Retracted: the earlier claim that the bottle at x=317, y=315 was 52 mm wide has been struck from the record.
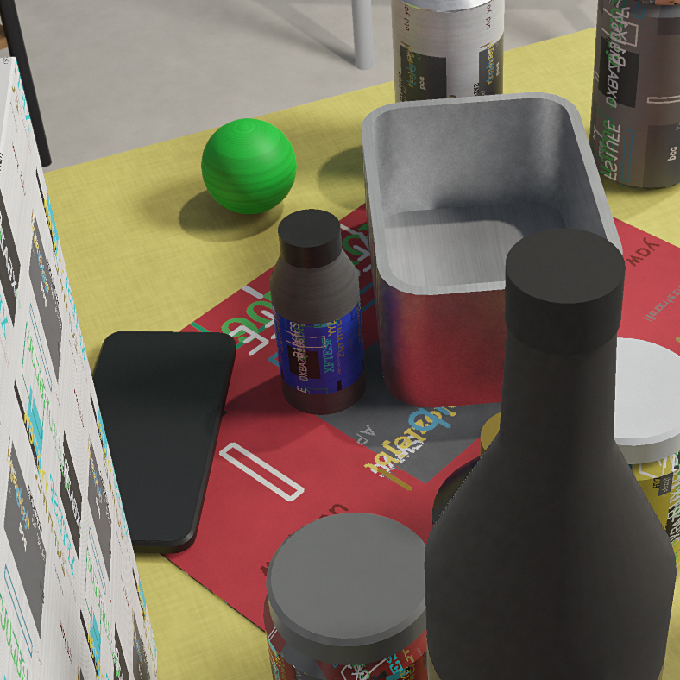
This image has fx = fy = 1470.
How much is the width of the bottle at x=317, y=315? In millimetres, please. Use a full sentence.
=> The span of the bottle at x=317, y=315 from edge to edge is 43 mm.
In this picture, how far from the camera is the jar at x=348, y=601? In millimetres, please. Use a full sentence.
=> The scene depth at the jar at x=348, y=601 is 531 mm.
